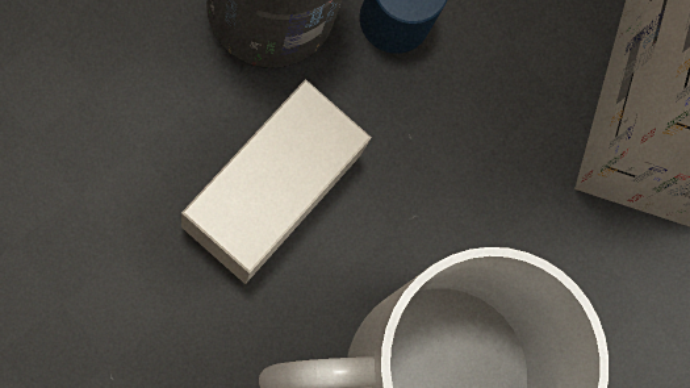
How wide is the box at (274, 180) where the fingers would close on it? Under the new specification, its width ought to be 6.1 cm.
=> 3.5 cm.
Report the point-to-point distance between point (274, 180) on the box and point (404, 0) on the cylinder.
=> 8.6 cm.
